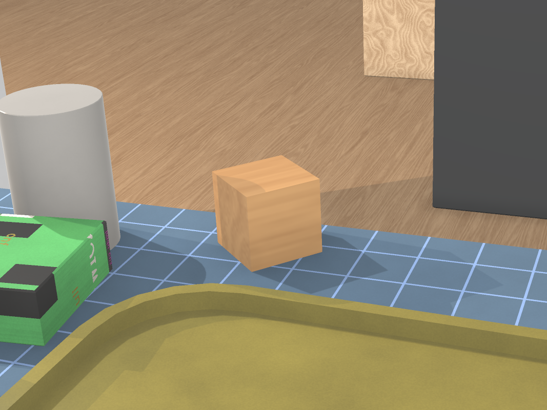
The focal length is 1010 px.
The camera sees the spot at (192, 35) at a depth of 347.2 cm.
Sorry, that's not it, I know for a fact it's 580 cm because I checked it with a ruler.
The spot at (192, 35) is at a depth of 580 cm.
